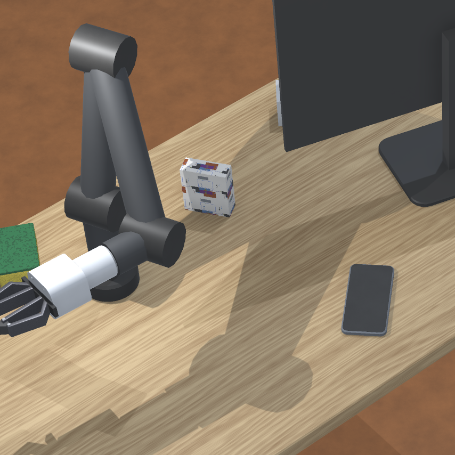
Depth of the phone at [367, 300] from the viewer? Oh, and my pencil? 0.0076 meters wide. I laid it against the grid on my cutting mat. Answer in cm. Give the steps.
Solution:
Actual size: about 6.8 cm
Endpoints: (346, 297), (390, 302)
Size in the image = sqrt((390 - 346)^2 + (302 - 297)^2) = 44 px
Focal length: about 2040 px
Distance = focal length * actual size / size in the image = 2040 * 6.8 / 44 = 315.3 cm
